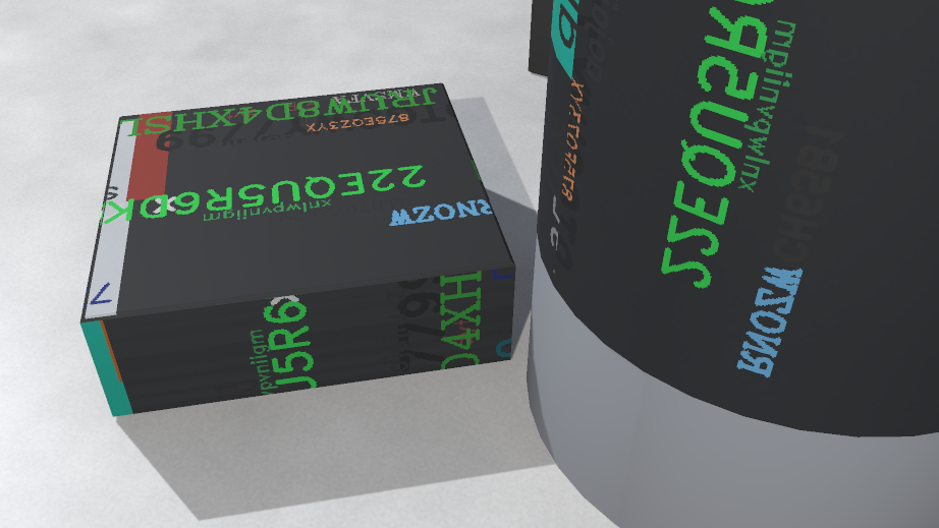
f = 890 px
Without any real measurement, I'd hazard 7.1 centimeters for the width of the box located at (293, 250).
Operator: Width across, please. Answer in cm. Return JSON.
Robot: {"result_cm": 8.3}
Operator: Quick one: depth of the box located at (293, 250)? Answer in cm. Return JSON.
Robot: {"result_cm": 17.9}
